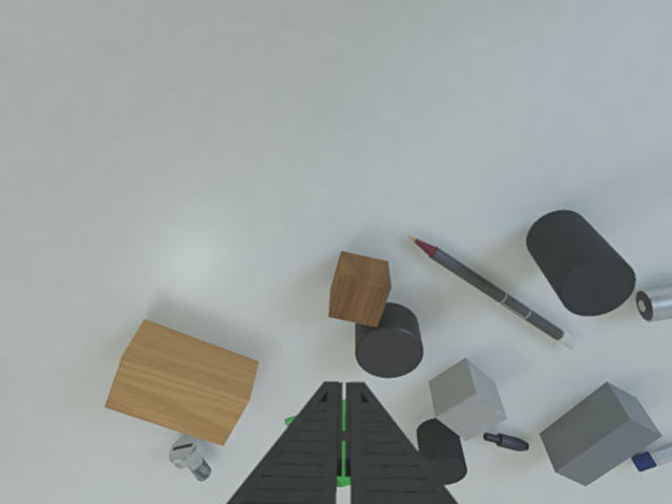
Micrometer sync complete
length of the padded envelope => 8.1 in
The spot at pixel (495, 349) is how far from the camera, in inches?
about 11.2 in
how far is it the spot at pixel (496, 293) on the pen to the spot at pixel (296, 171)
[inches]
about 5 in
